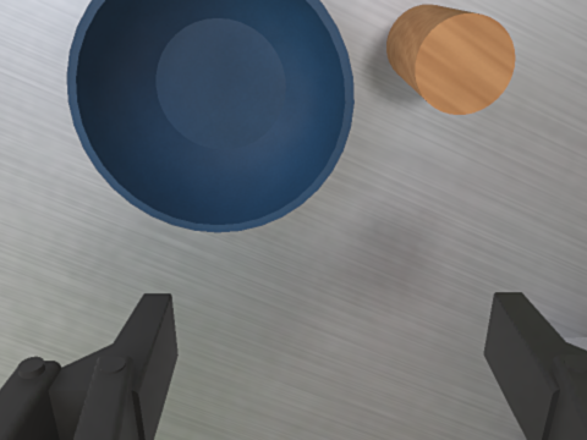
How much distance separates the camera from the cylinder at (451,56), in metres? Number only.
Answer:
0.159
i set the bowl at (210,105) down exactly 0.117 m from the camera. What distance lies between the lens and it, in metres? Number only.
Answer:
0.117
